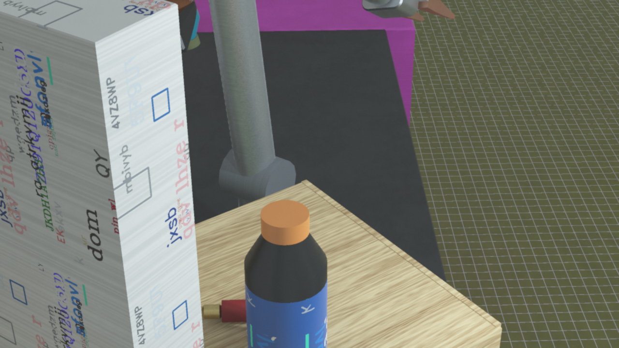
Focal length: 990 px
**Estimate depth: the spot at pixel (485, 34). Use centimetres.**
about 373.5 cm

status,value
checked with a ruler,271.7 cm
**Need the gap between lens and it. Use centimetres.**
271.7 cm

